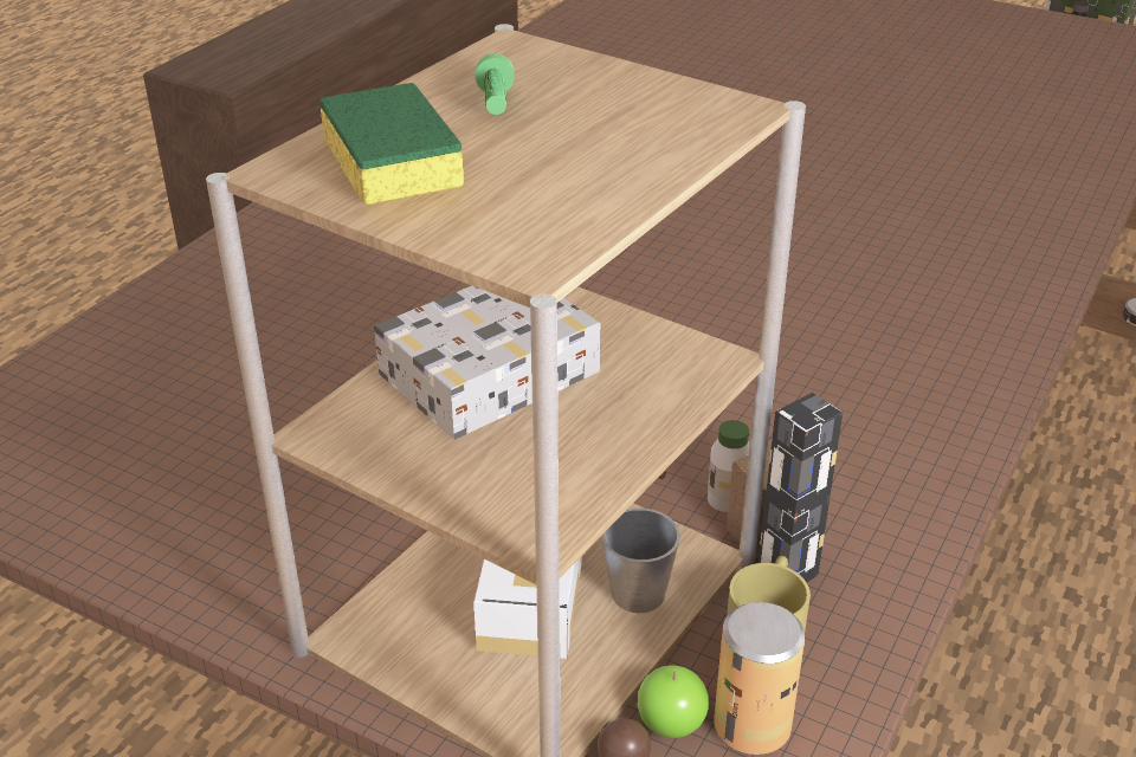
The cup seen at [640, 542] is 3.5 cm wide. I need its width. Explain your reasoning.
Physical span ≈ 3.5 cm, as given
There's nothing to calculate: the width is 3.5 cm.
